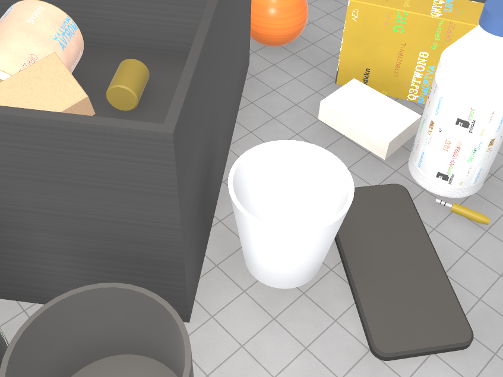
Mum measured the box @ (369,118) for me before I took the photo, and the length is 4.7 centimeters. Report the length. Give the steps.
True span = 4.7 cm (your figure)
Answer: 4.7 cm
